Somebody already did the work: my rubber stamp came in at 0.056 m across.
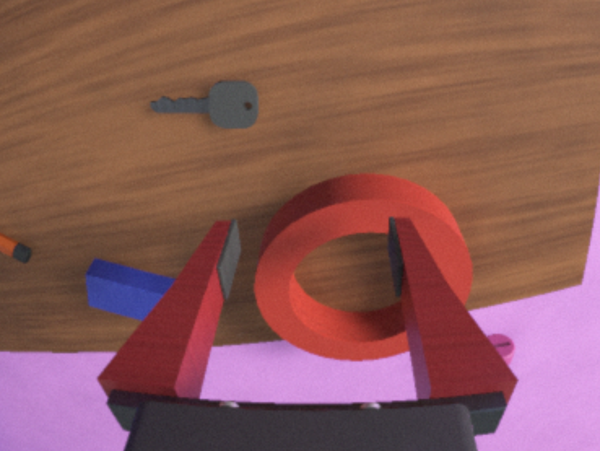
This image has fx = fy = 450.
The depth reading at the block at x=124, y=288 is 0.242 m.
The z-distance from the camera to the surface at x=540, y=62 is 0.175 m.
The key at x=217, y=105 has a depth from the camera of 0.192 m.
